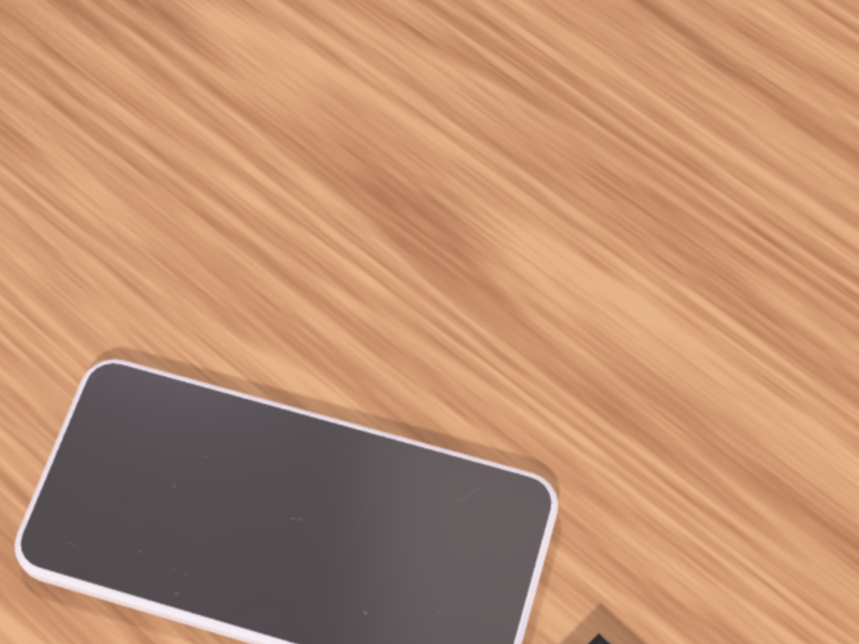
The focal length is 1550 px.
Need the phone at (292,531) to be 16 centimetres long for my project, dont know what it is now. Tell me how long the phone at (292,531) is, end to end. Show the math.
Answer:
Distance from the camera ≈ 45.6 cm
Endpoints: (47, 461), (533, 600)
Size in pixels = sqrt((533 - 47)^2 + (600 - 461)^2) = 505 px
Real size = distance from the camera * size in pixels / focal length = 45.6 * 505 / 1550 = 14.9 cm
